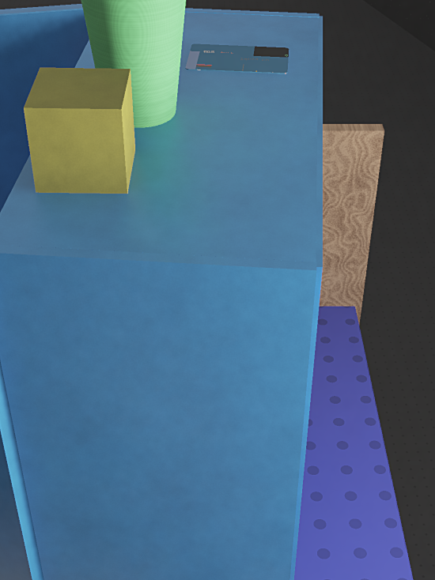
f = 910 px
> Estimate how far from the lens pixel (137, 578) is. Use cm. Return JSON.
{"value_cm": 74.6}
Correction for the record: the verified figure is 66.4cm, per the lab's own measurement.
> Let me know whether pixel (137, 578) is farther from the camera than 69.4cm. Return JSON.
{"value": false}
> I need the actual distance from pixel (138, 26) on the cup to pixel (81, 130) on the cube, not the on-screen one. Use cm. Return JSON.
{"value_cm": 8.7}
